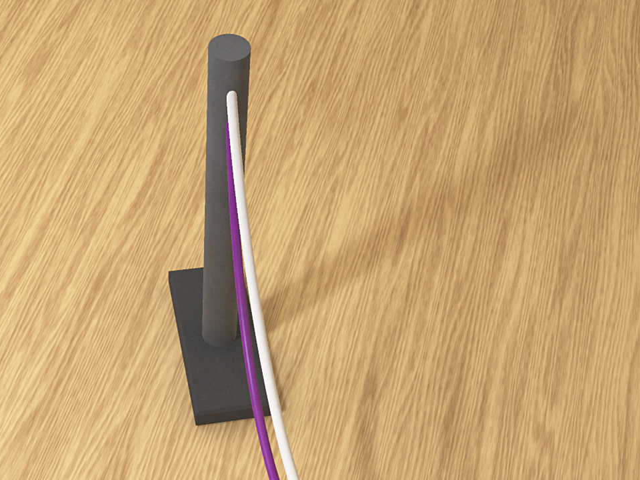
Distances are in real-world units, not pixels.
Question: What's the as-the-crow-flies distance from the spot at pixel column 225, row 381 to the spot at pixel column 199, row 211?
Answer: They're about 0.167 m apart.

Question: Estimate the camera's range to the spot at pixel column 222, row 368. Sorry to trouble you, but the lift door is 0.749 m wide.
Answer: It's roughly 0.863 m from the lens.

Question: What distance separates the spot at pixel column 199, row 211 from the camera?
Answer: It's roughly 0.978 m from the lens.

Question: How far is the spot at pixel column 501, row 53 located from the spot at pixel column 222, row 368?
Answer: About 0.421 m.

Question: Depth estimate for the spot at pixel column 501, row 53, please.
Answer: Somewhere near 1.13 m.

